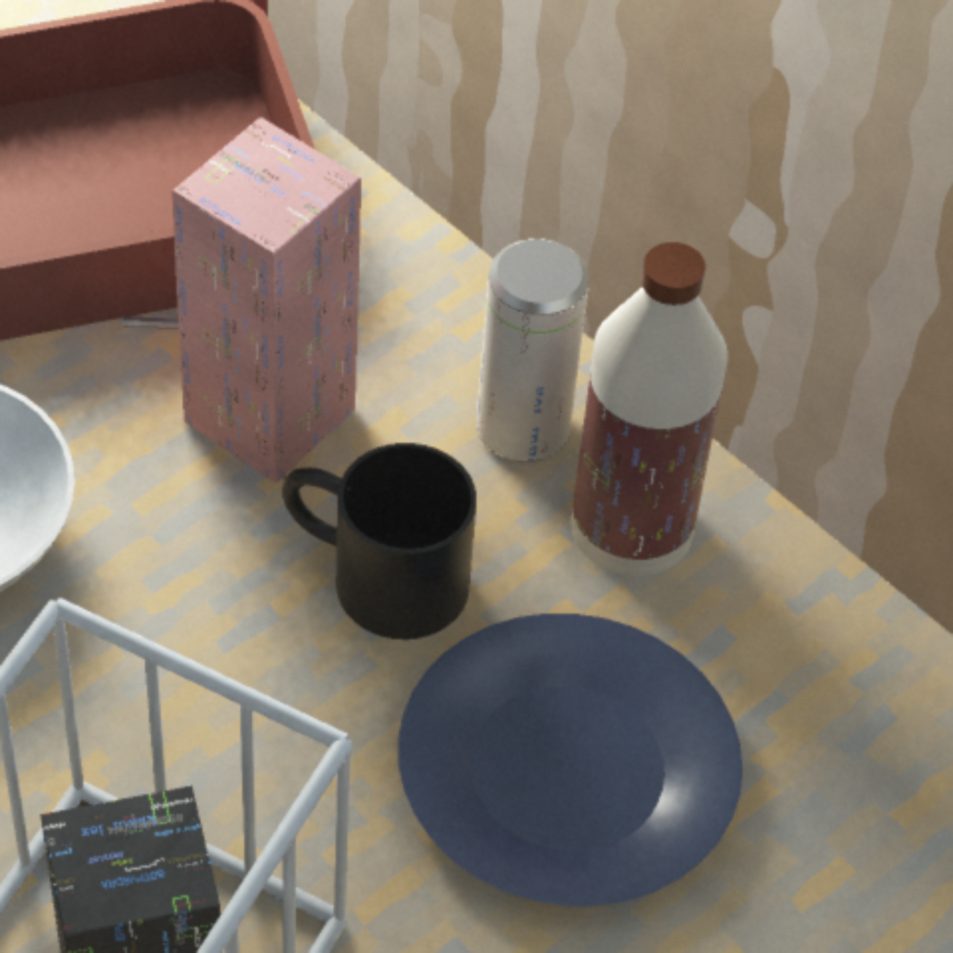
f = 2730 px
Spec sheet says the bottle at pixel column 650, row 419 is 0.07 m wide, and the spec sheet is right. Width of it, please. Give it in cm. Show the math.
Real size ≈ 7.0 cm (as stated)
No estimate is needed, so the answer is 7.0 cm.
